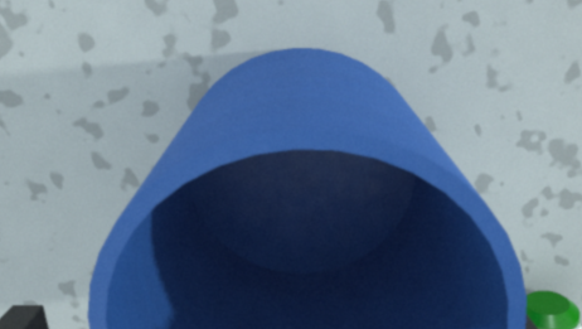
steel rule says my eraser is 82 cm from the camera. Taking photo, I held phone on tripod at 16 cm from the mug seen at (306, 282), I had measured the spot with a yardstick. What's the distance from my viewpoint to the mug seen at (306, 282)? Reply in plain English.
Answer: The distance between the lens and the mug seen at (306, 282) is 16 cm.
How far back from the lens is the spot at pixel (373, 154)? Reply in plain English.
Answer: The range from the camera to the spot at pixel (373, 154) is 7.5 cm.
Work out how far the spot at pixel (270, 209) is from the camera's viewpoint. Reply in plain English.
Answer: Seen from the camera, the spot at pixel (270, 209) lies at a depth of 15.8 cm.
